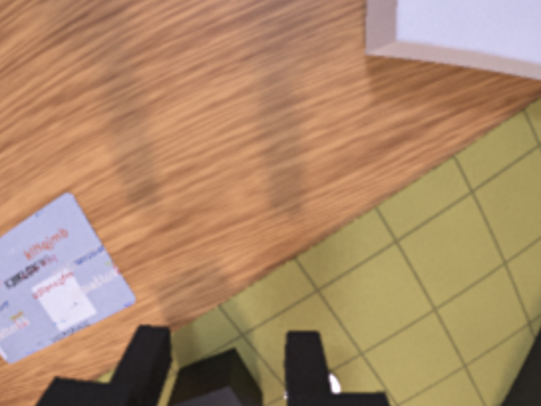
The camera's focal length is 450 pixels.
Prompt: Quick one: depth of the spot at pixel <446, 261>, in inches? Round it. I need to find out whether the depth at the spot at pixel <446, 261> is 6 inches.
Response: 7 inches

